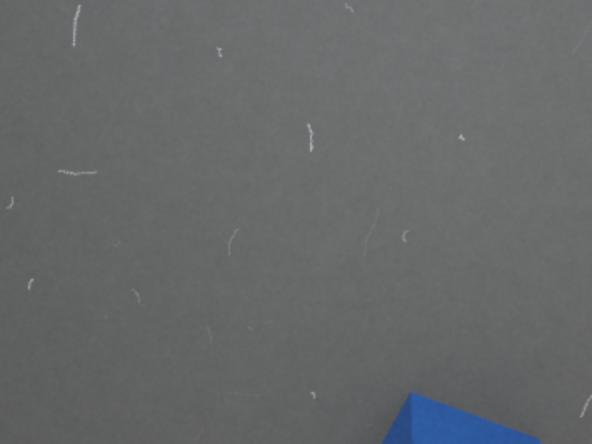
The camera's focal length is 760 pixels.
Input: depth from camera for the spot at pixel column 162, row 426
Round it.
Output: It's 21 cm away.
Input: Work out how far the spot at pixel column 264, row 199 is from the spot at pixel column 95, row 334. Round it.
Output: 6 cm
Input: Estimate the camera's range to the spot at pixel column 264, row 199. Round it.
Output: Around 18 cm.
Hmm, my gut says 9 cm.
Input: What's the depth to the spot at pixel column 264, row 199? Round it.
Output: I'd say 18 cm.
